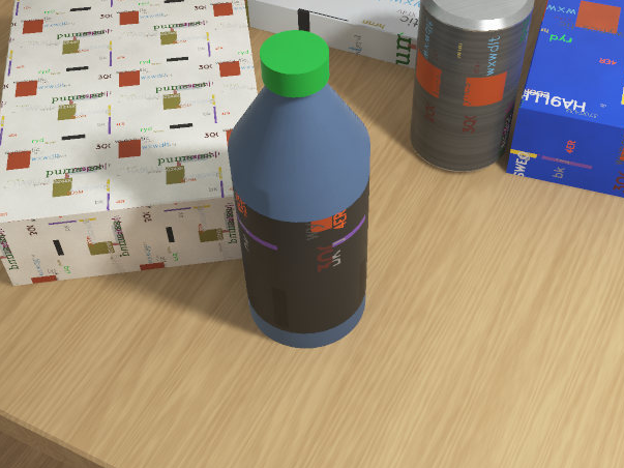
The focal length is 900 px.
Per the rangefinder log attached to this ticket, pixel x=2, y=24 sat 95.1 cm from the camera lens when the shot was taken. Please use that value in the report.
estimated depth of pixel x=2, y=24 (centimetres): 95.1
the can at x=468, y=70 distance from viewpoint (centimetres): 70.5
